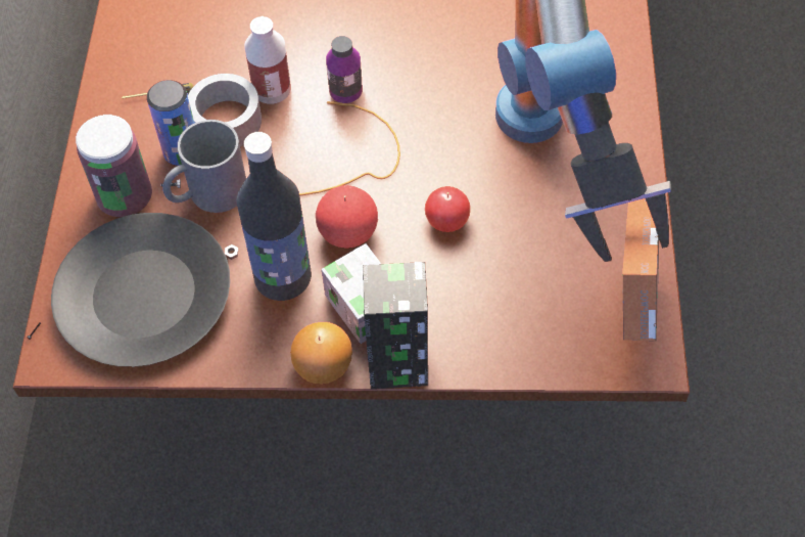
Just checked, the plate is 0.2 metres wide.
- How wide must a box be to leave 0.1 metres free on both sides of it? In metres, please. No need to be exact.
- 0.4 metres
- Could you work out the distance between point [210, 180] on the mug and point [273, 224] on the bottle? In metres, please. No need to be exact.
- about 0.2 metres
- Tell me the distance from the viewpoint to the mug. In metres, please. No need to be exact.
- about 1.5 metres
